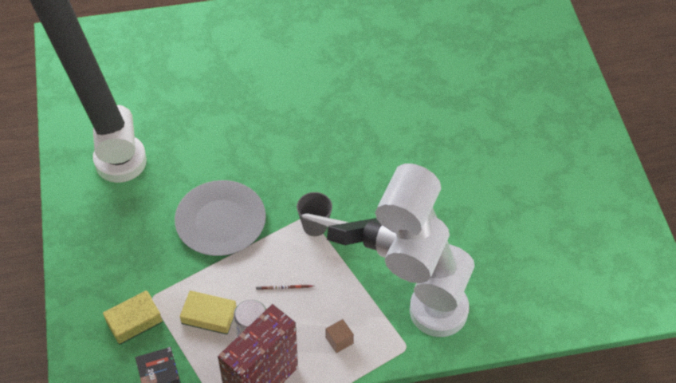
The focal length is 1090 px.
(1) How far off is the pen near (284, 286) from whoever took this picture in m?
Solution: Approx. 2.31 meters
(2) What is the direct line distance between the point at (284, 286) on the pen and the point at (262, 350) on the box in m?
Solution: Approx. 0.31 meters
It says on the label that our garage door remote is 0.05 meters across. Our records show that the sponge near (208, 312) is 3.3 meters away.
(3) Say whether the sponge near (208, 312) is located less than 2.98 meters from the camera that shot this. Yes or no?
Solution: No
